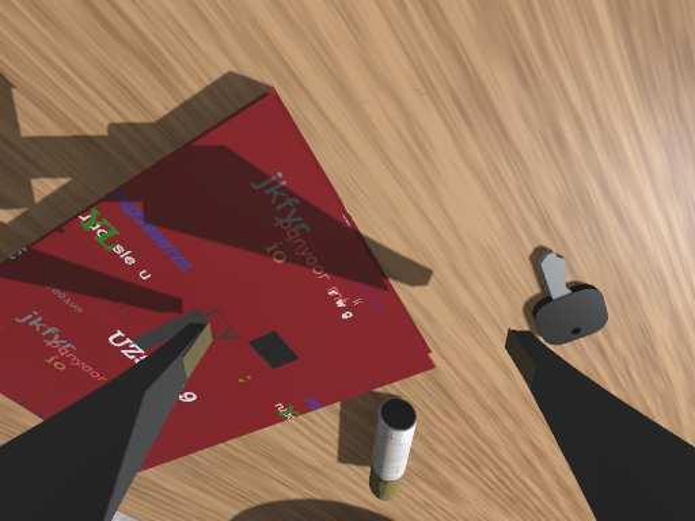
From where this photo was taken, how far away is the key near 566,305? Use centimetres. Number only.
14.5
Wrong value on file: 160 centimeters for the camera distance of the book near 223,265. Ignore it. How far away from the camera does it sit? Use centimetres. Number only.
12.7
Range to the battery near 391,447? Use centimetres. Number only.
17.2
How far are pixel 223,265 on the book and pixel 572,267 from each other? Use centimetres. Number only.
13.1
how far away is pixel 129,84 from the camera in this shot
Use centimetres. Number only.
10.6
